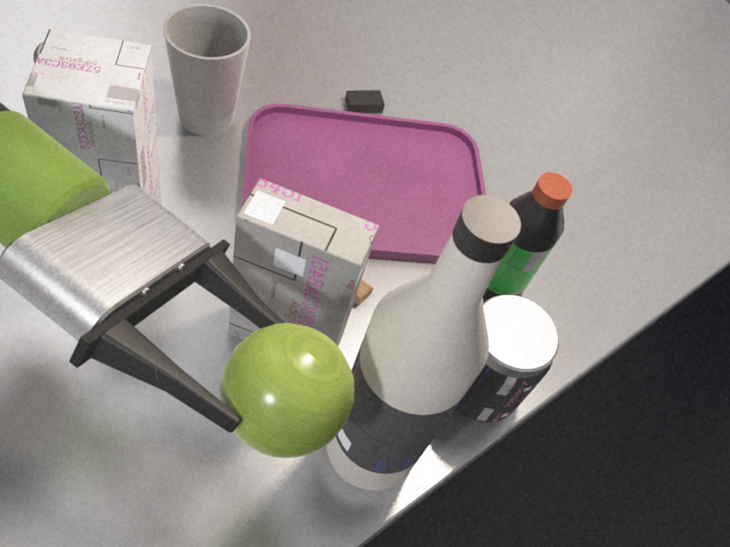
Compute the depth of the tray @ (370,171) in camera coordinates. 76.5 cm
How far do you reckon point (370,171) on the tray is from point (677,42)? 55.7 cm
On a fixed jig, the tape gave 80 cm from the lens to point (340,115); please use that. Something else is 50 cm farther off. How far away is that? 130 cm
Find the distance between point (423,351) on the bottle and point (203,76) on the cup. 39.8 cm
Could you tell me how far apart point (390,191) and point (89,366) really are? 34.2 cm
